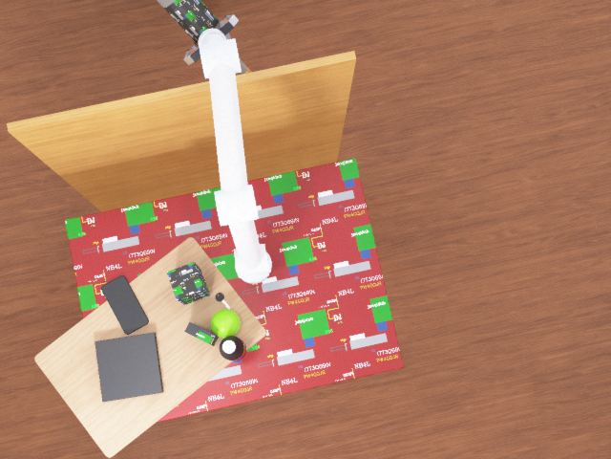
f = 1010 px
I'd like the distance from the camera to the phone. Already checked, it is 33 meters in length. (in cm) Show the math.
33 meters can't be right, so I'll go by the picture.
Real size ≈ 14.5 cm
Opposite edges: (111, 280), (138, 329)
Size in pixels = √((138 − 111)² + (329 − 280)²) = 56 px
Distance from the camera = focal length × real size ÷ size in pixels = 1010 × 14.5 ÷ 56 = 261.5 cm
